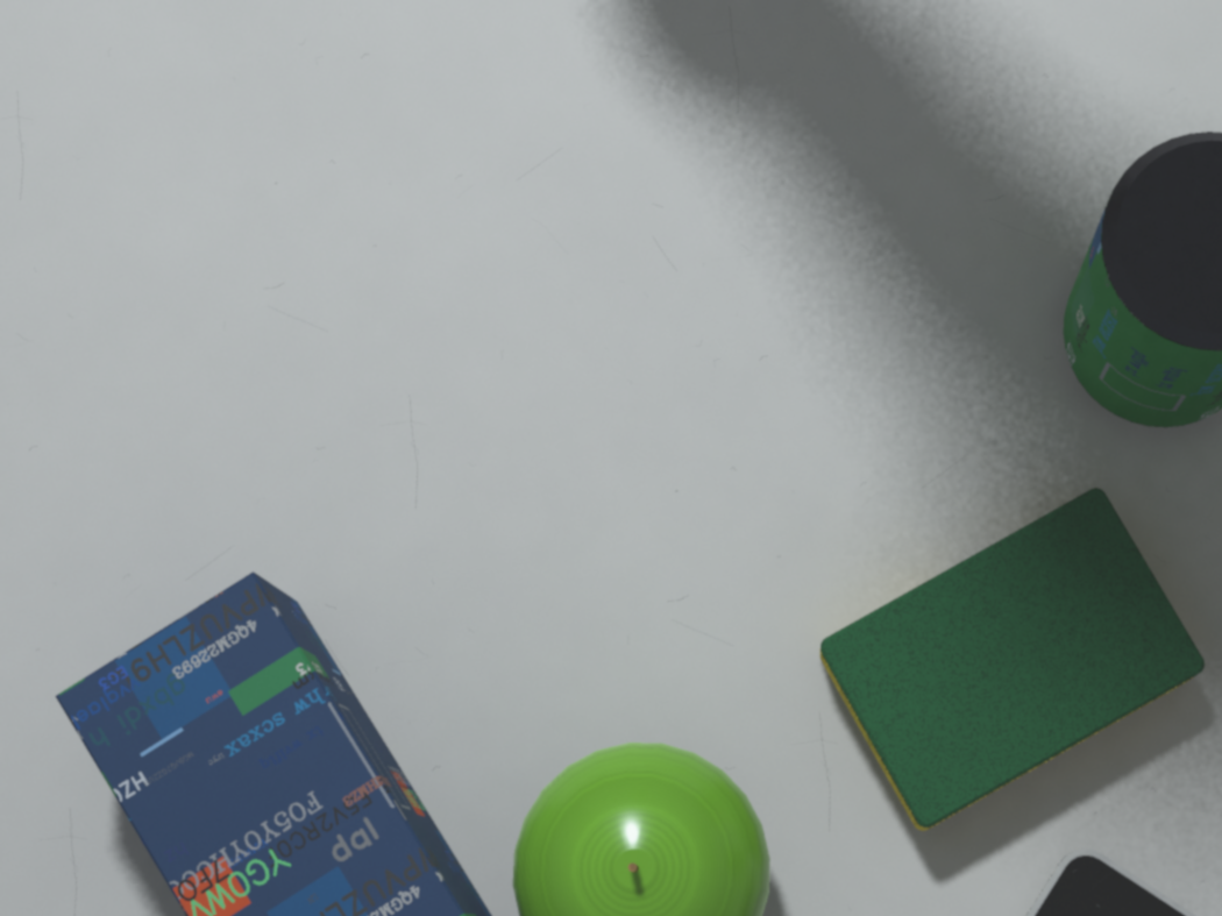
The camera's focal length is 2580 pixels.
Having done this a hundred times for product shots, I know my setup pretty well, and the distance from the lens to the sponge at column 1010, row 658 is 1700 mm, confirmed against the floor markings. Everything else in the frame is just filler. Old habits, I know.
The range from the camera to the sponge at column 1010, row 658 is 1700 mm.
